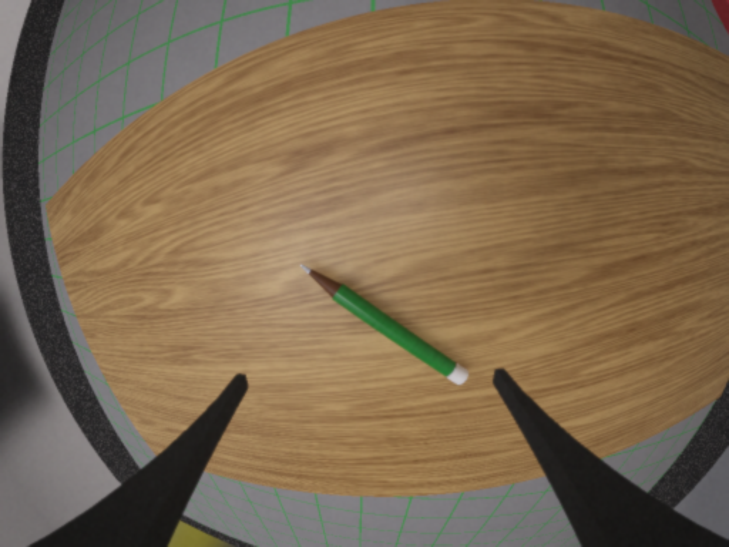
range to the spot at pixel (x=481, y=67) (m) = 0.101
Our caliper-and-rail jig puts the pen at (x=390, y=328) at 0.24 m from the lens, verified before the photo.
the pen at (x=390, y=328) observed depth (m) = 0.24
